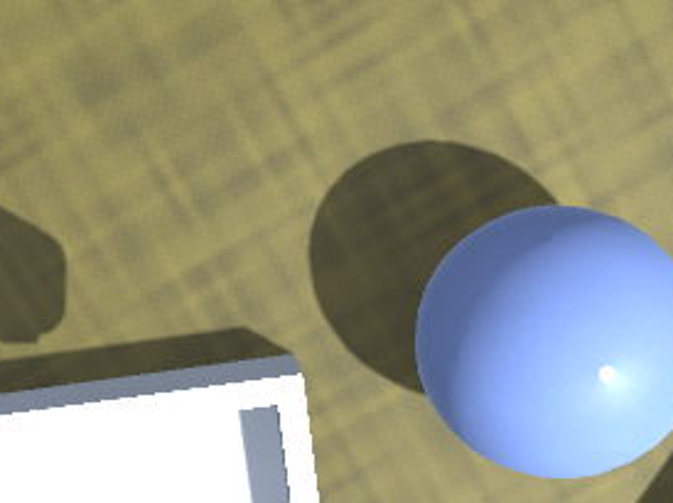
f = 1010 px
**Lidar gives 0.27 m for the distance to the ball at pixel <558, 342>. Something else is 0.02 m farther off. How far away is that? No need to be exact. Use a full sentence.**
That comes to 0.29 m.

